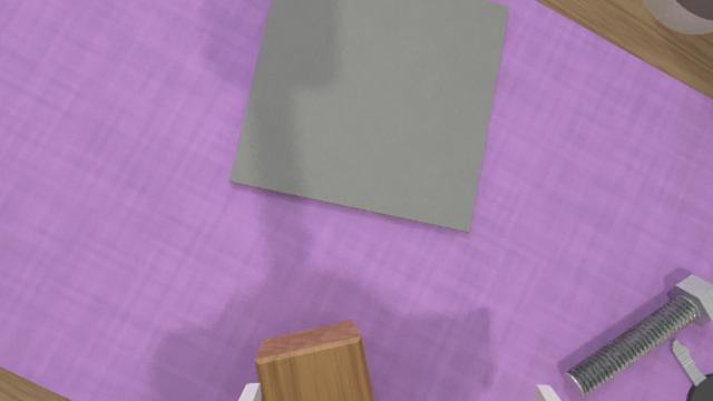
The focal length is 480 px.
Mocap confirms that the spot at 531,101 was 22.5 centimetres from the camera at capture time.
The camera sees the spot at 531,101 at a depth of 22.5 centimetres.
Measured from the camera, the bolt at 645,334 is 20.8 centimetres away.
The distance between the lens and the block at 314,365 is 16.8 centimetres.
